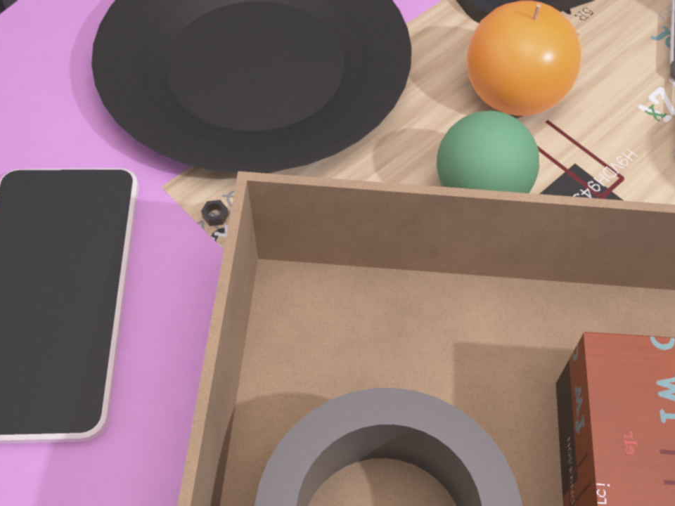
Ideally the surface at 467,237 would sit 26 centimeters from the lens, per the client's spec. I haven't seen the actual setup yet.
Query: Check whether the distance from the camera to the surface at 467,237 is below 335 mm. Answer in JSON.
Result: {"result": false}
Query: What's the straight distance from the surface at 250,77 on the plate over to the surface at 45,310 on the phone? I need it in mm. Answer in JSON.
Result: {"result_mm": 191}
